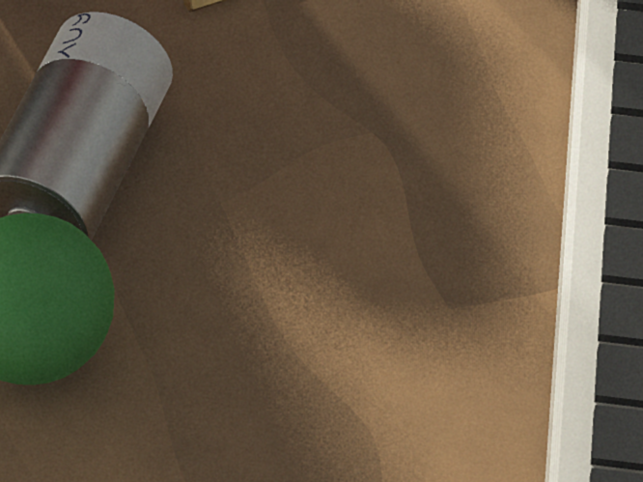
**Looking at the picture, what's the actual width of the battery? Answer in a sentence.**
Width-wise, the battery comes in at 32 mm.

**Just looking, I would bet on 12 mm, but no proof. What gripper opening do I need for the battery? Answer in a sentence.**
For the battery, the width is 32 mm.

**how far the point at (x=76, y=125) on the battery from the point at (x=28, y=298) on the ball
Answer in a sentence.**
Measured in 3D, the distance from the point at (x=76, y=125) on the battery to the point at (x=28, y=298) on the ball is 62 mm.

